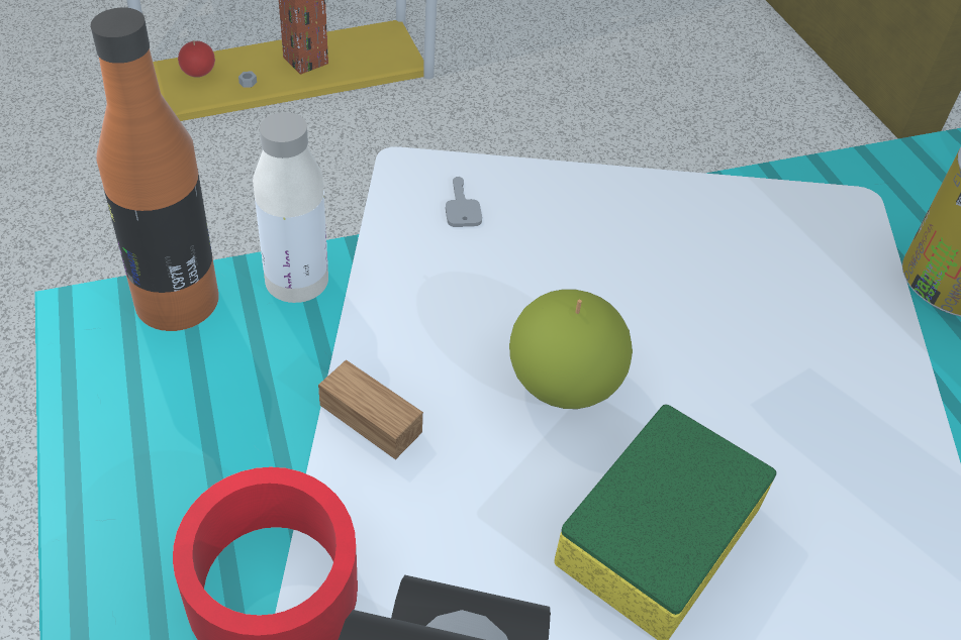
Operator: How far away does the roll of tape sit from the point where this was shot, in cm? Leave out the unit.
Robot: 59
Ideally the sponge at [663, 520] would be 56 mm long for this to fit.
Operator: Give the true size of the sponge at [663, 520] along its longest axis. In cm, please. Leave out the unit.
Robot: 11.6
